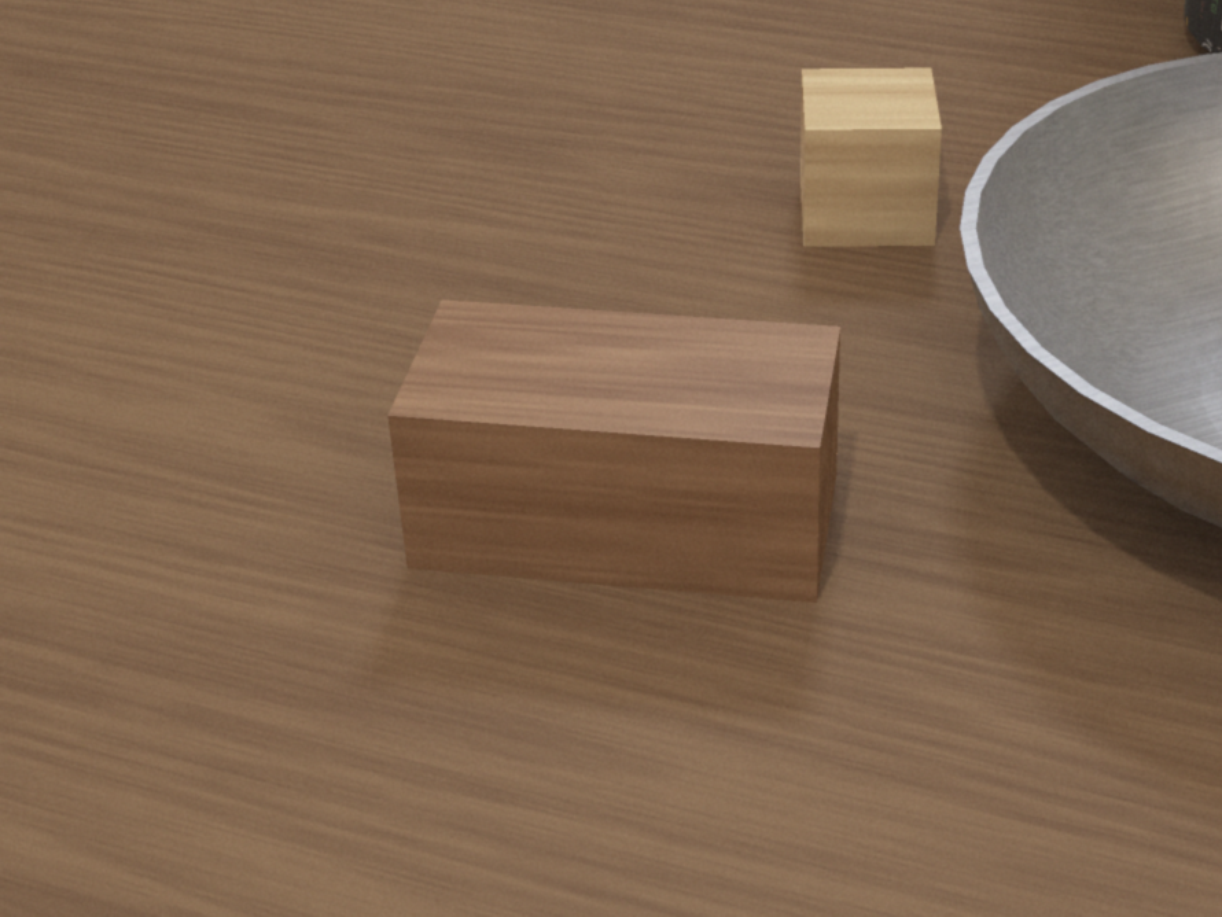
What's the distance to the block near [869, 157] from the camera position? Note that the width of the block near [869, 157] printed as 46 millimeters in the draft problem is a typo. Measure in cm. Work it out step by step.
True size ≈ 3.1 cm
Edge pixels: (801, 157), (939, 157)
Size in pixels = 939 - 801 = 138 px
Focal length ≈ 2070 px
Distance from the camera = focal length × true size / size in pixels = 2070 × 3.1 / 138 = 46.5 cm
